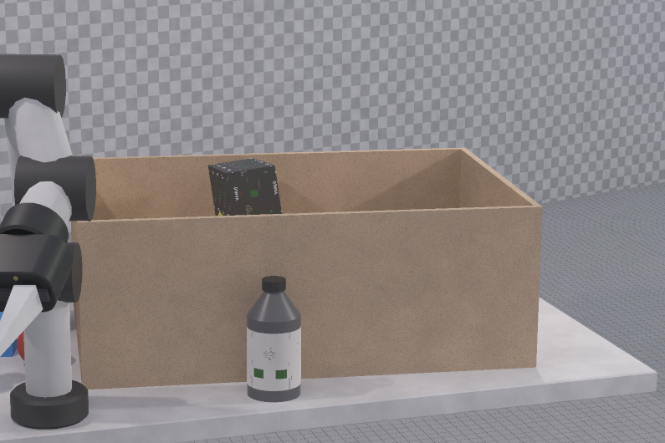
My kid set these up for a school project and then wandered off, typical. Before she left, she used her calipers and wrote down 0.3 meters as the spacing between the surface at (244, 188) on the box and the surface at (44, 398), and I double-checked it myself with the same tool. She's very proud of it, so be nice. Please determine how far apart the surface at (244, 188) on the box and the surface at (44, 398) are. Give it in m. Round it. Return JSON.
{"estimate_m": 0.3}

